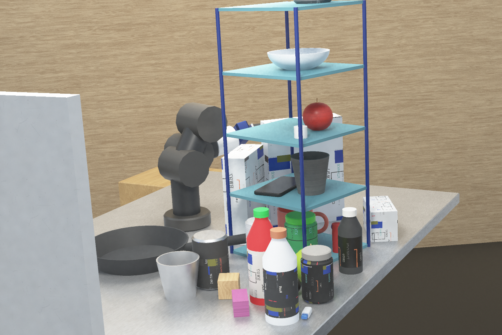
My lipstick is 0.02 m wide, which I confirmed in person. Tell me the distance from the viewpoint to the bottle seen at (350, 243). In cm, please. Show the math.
Real span ≈ 5.0 cm
Endpoints: (338, 241), (362, 240)
Apparent span = √((362 − 338)² + (241 − 240)²) = 24 px
Focal length ≈ 800 px
Depth = focal length × real span / apparent span = 800 × 5.0 / 24 = 166.7 cm
